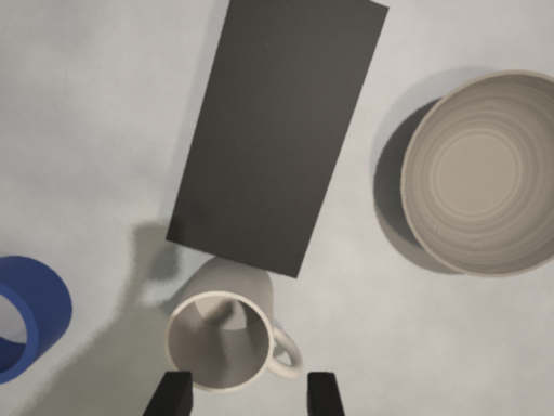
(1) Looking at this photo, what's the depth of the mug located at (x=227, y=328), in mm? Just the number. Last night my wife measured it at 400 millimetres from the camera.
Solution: 400
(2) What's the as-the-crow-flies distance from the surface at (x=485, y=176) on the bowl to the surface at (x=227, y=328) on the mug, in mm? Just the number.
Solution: 327
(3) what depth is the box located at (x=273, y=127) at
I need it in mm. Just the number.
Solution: 314
